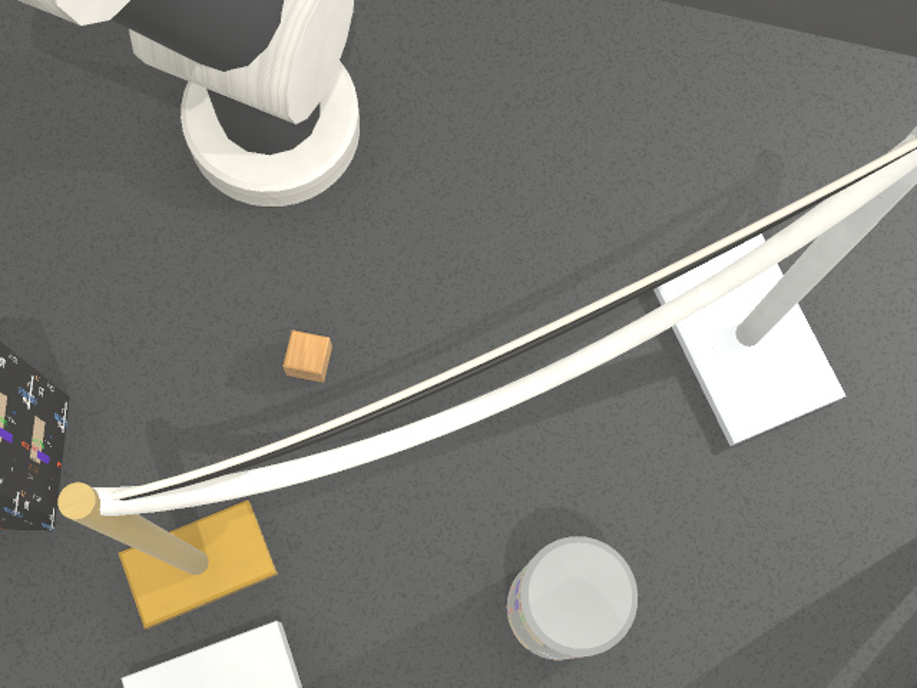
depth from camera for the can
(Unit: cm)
66.1 cm
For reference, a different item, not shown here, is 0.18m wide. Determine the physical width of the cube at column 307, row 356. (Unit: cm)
2.8 cm
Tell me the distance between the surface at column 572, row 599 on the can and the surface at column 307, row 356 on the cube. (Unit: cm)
25 cm
